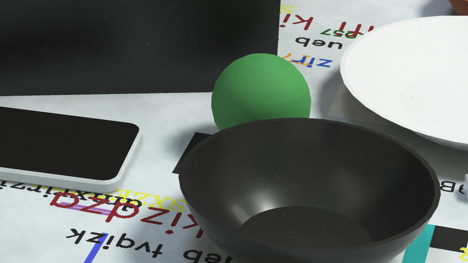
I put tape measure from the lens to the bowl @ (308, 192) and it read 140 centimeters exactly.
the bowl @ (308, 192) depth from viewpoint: 140 centimeters
